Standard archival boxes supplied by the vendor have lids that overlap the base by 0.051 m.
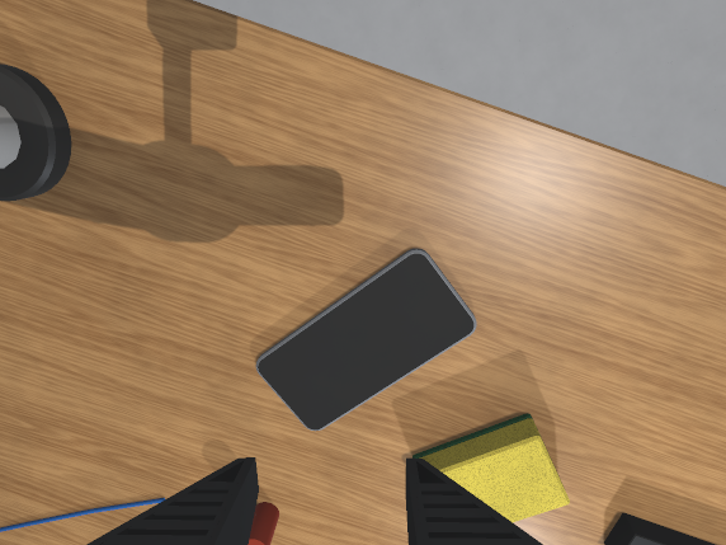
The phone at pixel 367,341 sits 0.374 m from the camera.
